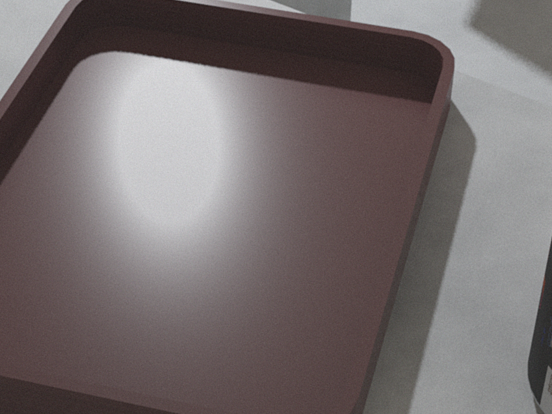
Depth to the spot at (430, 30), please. 38.2 in.
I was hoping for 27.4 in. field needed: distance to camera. 38.2 in.
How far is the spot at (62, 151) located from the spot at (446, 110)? 6.2 in.
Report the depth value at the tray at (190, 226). 21.5 in.
